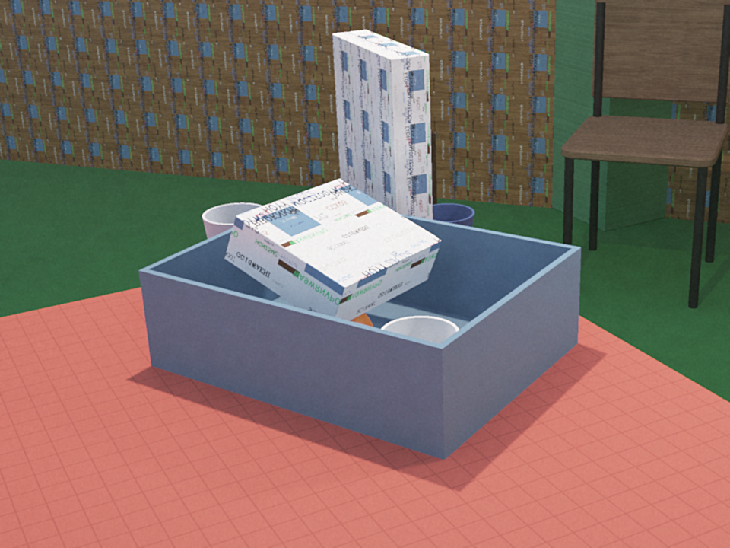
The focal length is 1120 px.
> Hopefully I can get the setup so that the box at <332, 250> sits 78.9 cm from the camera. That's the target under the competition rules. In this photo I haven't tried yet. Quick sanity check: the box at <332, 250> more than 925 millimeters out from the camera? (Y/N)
Y
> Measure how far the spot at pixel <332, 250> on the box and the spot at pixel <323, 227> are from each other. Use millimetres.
49
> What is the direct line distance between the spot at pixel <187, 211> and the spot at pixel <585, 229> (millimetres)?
1516
